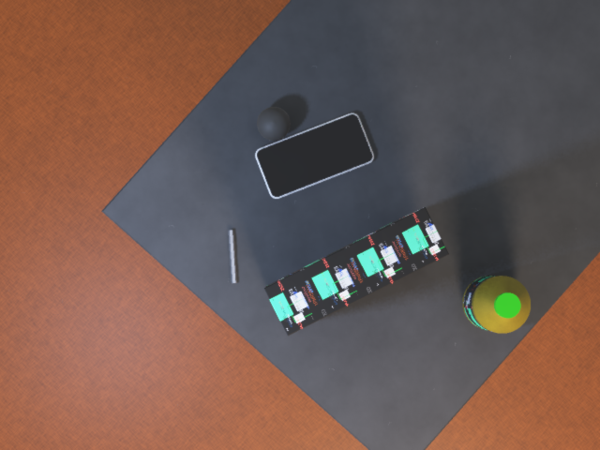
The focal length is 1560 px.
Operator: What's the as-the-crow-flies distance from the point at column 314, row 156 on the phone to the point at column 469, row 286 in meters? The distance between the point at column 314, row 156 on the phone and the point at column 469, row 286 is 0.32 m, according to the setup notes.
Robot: Based on your figure, 0.32 m.
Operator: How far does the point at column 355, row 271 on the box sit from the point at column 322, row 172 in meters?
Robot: It comes to 0.37 m.
